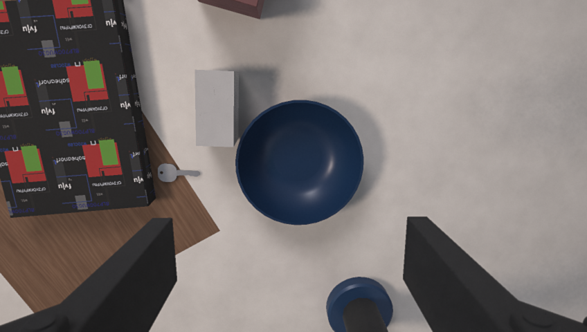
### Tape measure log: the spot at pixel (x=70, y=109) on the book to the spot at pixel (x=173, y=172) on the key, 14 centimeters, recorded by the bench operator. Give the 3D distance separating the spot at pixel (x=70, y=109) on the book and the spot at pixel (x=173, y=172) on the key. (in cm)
14

